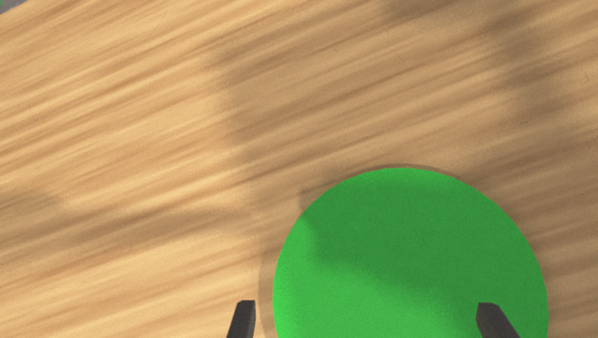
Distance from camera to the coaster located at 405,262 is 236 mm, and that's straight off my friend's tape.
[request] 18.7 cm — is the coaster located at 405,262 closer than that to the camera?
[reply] no
